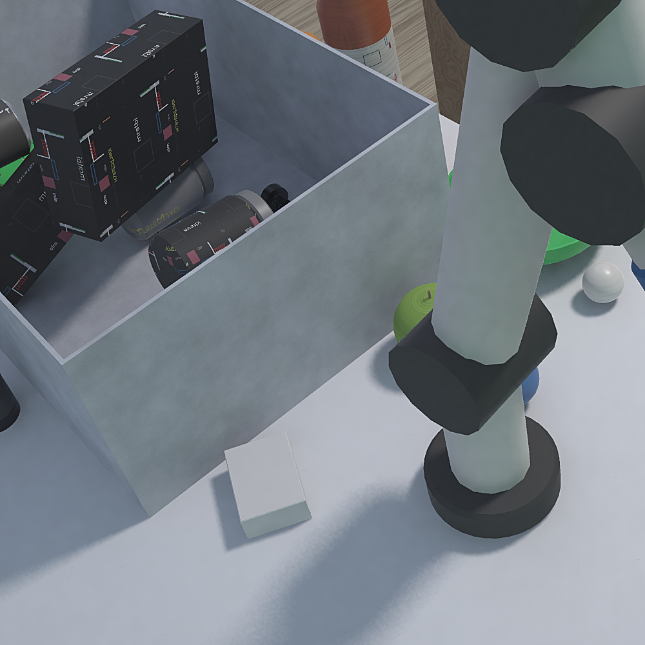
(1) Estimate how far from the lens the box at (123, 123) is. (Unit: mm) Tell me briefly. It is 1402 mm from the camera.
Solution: Using the given value, 1402 mm.
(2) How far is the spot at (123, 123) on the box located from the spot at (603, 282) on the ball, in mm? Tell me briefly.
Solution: It comes to 620 mm.
